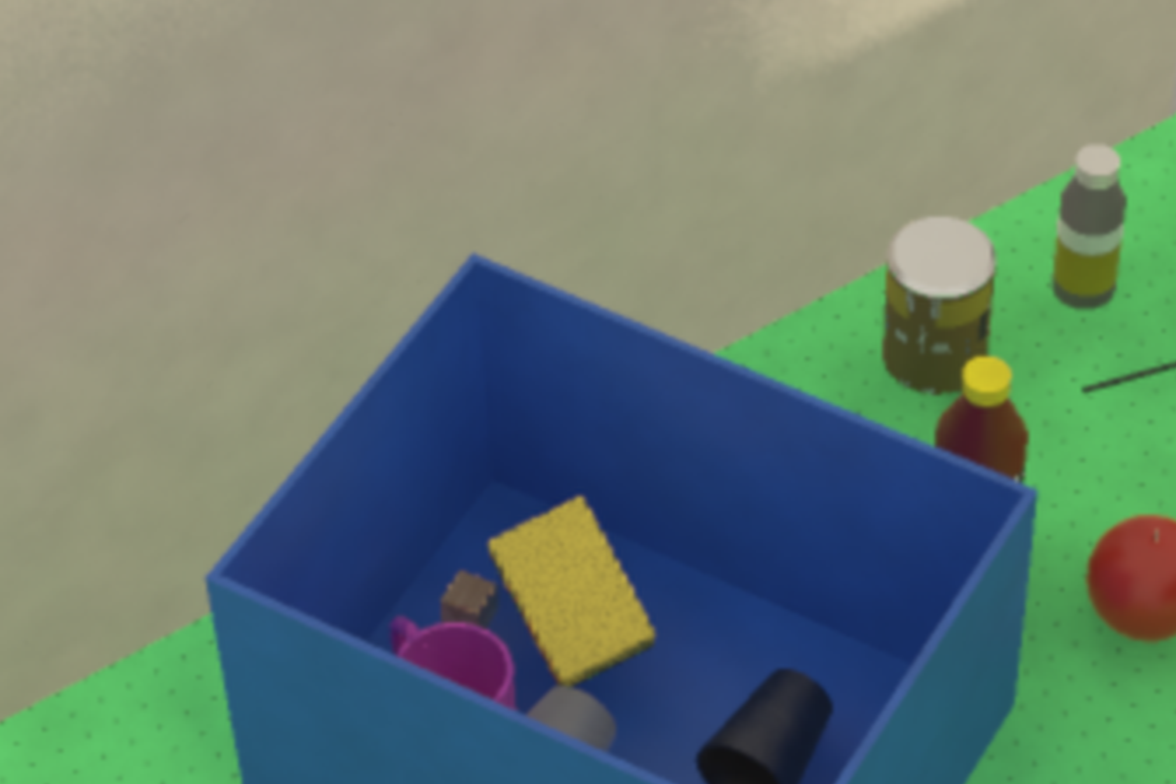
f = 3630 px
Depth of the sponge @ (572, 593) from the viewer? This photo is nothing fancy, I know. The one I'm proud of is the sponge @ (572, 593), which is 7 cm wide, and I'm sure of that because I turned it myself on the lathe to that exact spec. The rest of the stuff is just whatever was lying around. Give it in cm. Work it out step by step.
True size ≈ 7.0 cm (as stated)
Edge pixels: (523, 619), (618, 568)
Size in the image = sqrt((618 - 523)^2 + (619 - 568)^2) = 108 px
Depth = focal length * true size / size in the image = 3630 * 7.0 / 108 = 235.3 cm
